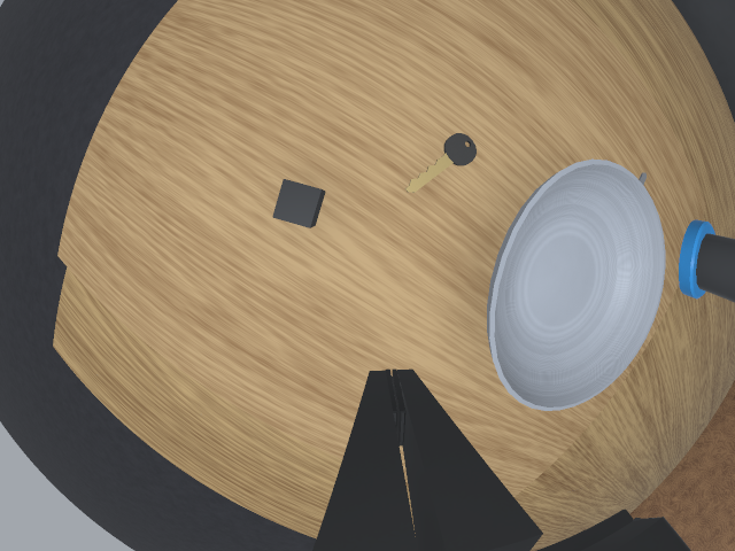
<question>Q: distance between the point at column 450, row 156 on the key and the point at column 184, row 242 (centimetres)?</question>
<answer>The distance is about 17.6 cm.</answer>
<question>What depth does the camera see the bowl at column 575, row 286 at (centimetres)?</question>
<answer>It's about 17.9 cm away.</answer>
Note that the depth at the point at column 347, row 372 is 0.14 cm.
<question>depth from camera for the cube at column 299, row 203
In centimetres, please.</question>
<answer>That's 14.3 cm.</answer>
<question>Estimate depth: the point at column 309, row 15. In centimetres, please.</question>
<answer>Depth: 13.4 cm.</answer>
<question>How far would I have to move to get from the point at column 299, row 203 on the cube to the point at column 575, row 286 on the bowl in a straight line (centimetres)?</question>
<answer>Roughly 19.9 cm.</answer>
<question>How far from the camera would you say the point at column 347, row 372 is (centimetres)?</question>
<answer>That 0.14 cm doesn't fit this picture. I'd estimate 19 cm.</answer>
